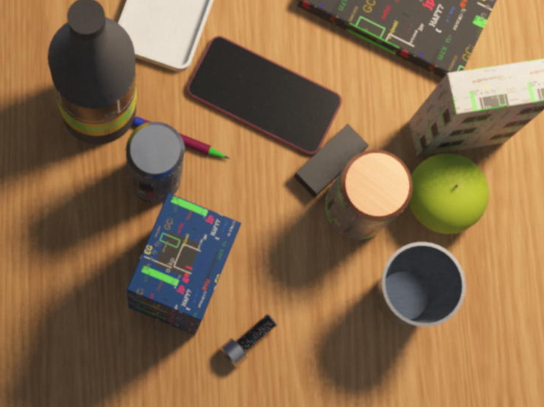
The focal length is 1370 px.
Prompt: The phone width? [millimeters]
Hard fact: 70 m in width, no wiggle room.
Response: Roughly 70mm. The 70 m figure must have the wrong number or unit.

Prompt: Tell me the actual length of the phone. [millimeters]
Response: 147mm.

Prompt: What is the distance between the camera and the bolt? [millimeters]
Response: 1301mm.

